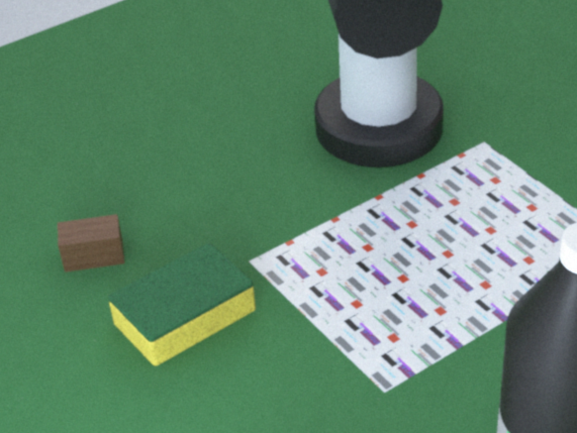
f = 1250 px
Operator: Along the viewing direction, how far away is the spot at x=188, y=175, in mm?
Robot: 1301 mm.
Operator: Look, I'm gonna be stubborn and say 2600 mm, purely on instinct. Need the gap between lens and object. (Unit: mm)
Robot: 1301 mm.
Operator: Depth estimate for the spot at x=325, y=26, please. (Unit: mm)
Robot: 1501 mm.
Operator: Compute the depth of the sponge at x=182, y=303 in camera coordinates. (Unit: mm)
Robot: 1108 mm.
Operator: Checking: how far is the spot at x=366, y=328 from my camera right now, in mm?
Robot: 1121 mm.
